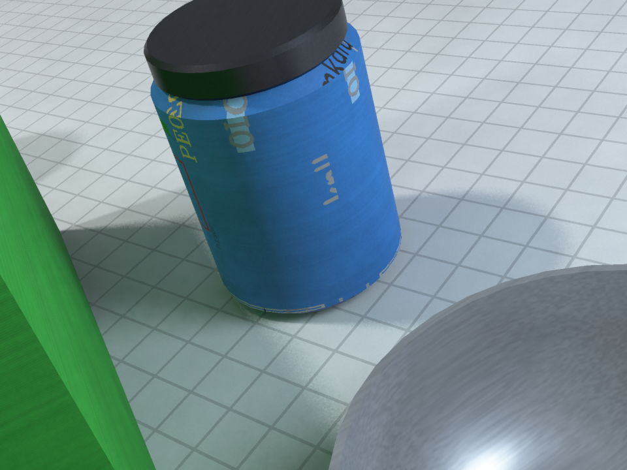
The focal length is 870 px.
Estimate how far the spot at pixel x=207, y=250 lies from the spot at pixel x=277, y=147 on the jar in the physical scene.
12.8 centimeters

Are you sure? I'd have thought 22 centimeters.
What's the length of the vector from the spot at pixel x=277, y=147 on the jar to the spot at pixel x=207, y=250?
12.8 centimeters

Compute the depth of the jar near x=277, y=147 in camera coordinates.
33.2 centimeters

